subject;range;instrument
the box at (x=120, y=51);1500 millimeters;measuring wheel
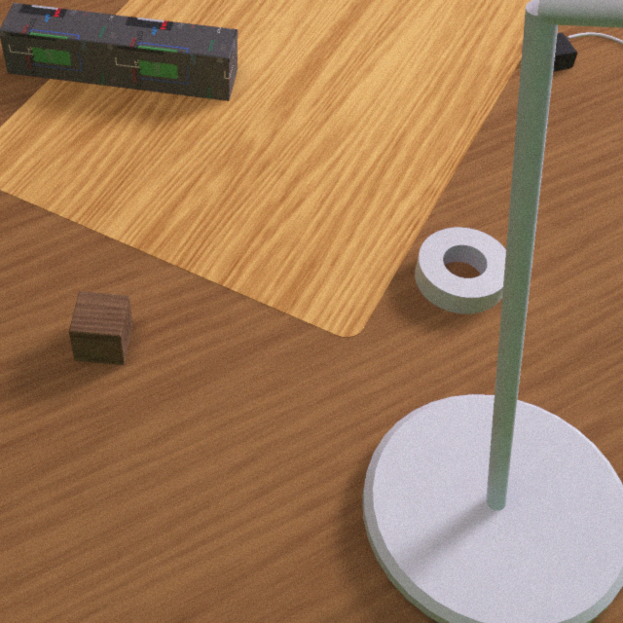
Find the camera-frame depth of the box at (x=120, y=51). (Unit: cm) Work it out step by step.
Distance: about 150.0 cm (your figure)
So the depth is 150.0 cm.
